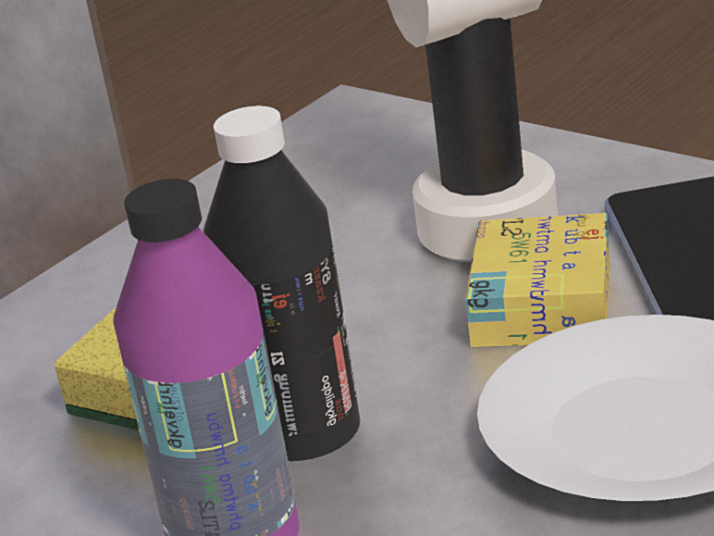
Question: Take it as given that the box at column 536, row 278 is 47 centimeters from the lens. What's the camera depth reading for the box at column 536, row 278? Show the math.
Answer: Distance = 47.0 cm, as given
So the depth is 47.0 cm.
